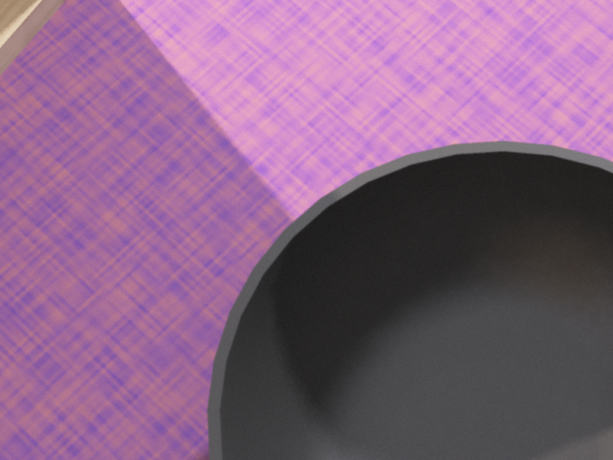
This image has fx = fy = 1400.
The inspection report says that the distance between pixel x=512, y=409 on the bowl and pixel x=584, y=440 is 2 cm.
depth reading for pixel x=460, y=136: 40 cm
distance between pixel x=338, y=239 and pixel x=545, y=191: 5 cm
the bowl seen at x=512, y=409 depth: 36 cm
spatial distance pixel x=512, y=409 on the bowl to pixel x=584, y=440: 2 cm
